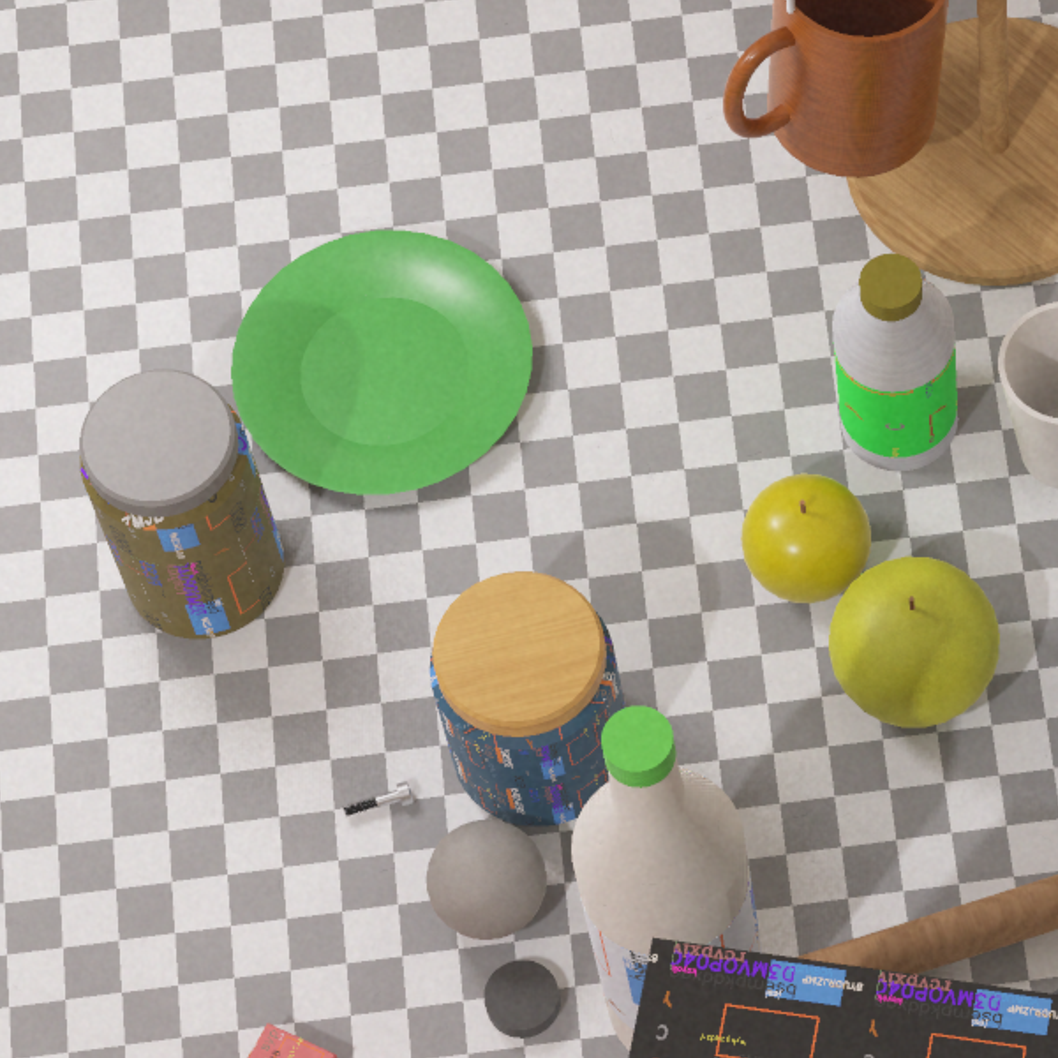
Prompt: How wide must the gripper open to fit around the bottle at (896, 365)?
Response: Roughly 0.06 m.

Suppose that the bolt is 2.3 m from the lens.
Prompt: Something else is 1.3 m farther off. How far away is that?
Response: 3.6 m.

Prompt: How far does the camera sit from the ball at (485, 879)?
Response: Roughly 2.23 m.

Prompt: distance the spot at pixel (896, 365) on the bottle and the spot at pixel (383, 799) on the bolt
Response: Roughly 0.32 m.

